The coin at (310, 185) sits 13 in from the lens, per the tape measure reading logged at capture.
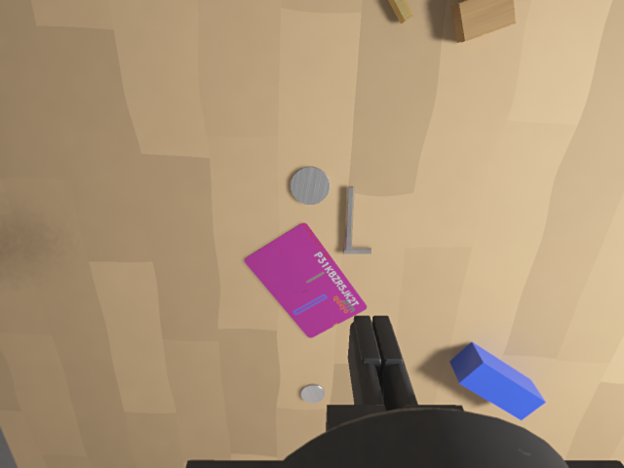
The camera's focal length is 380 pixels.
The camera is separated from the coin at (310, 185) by 13 in.
